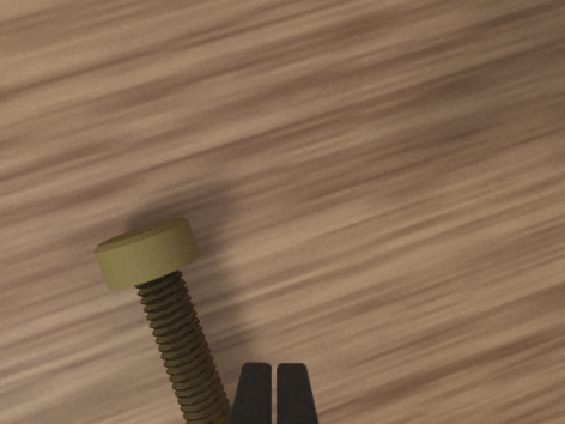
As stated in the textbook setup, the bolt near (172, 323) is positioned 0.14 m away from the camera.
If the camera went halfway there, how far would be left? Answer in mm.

70

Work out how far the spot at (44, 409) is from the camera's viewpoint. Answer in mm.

155

